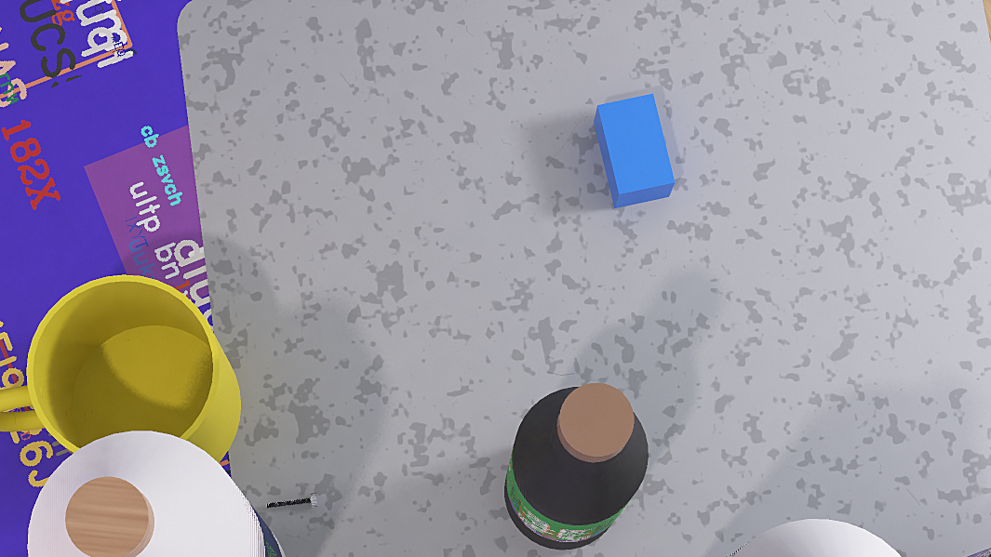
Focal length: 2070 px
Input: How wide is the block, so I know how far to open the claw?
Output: 3.3 cm.
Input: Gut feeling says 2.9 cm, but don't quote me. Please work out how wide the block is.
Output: 3.3 cm.
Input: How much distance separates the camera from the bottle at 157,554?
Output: 77 cm.
